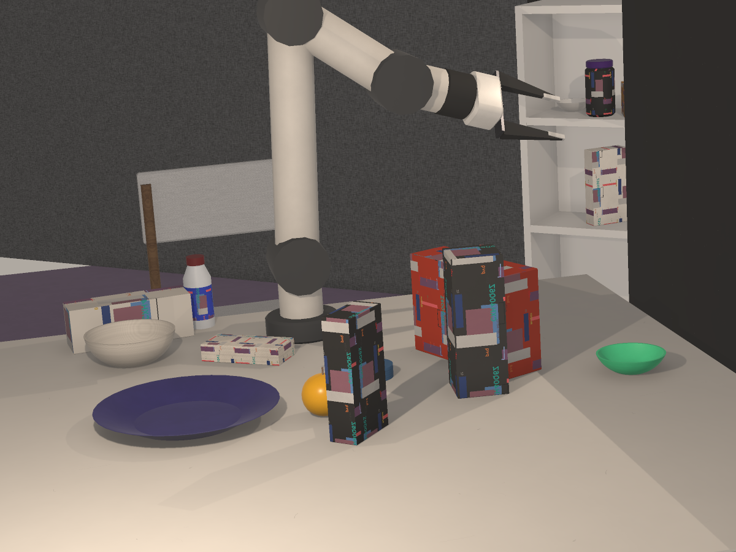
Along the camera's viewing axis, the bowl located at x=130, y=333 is 8.2 feet out.
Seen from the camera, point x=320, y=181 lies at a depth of 20.3 feet.
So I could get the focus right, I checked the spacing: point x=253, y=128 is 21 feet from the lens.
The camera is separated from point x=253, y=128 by 21 feet.
